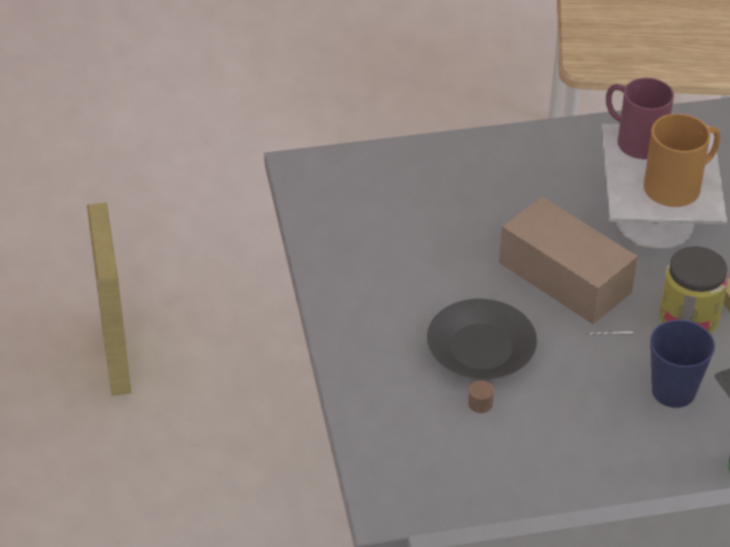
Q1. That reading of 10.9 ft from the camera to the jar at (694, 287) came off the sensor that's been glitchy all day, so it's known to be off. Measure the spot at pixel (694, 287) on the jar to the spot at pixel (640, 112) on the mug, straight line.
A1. around 1 ft

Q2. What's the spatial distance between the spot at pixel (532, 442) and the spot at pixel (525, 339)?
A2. around 0.6 ft

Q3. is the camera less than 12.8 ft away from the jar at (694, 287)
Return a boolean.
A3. true

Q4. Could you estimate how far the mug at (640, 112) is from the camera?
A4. around 9.5 ft

